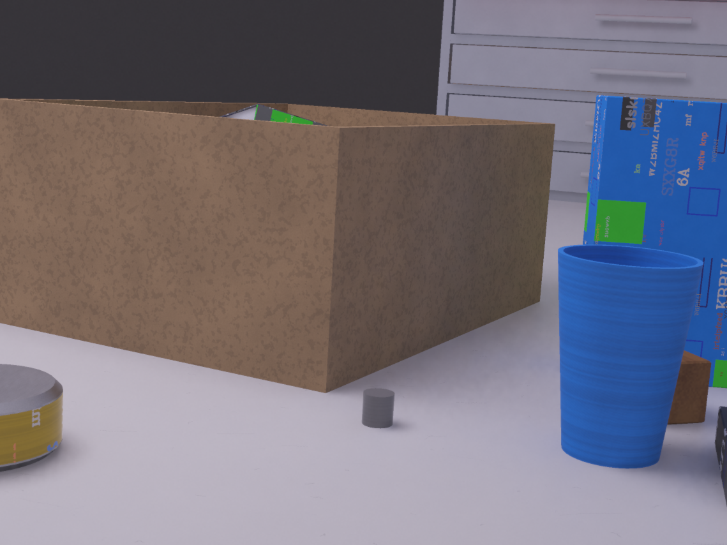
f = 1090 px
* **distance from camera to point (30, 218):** 81 cm
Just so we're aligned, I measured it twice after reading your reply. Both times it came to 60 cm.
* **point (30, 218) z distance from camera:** 60 cm
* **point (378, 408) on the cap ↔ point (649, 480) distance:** 11.7 cm
